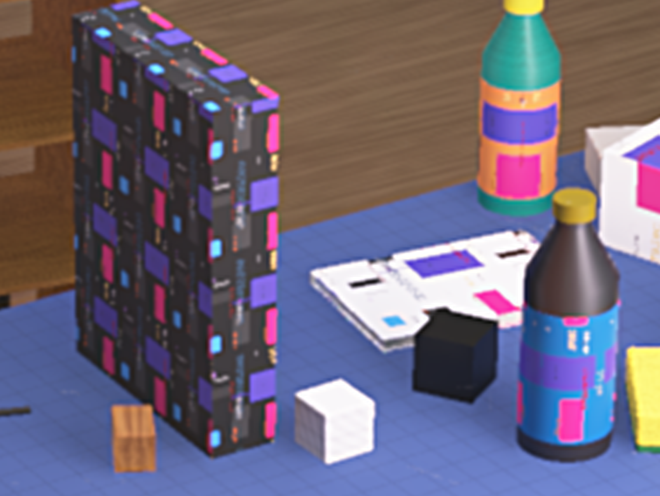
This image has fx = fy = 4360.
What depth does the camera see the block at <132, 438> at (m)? 3.05 m
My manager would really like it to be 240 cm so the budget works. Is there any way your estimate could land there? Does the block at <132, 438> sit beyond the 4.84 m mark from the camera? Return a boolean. false
